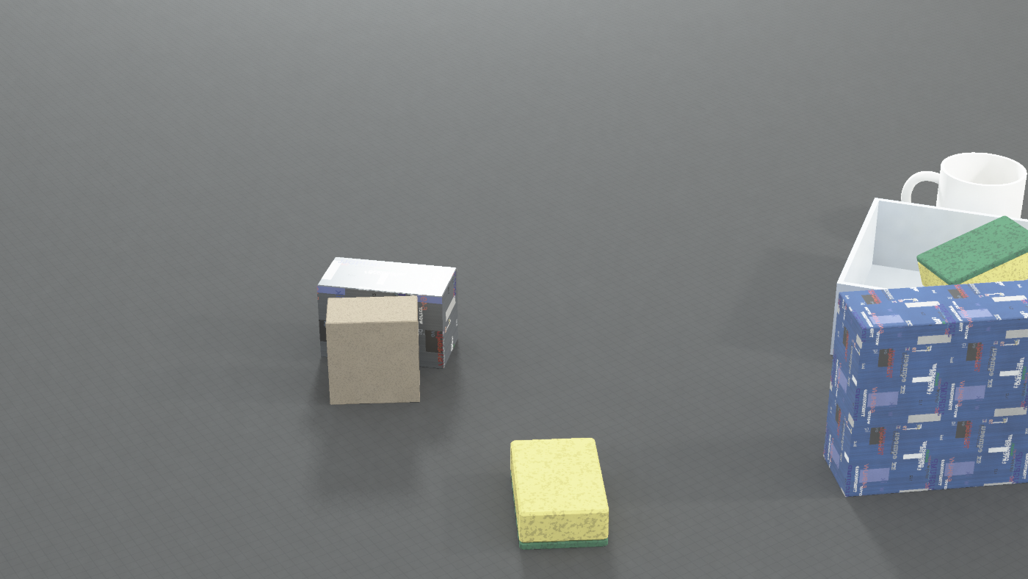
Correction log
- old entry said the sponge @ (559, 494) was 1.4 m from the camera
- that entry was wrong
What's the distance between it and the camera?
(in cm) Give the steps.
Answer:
Real span ≈ 7.2 cm
Edges: (513, 495), (604, 491)
Span in pixels = √((604 − 513)² + (495 − 491)²) = 91 px
Focal length ≈ 1750 px
Distance = focal length × real span / span in pixels = 1750 × 7.2 / 91 = 138.5 cm
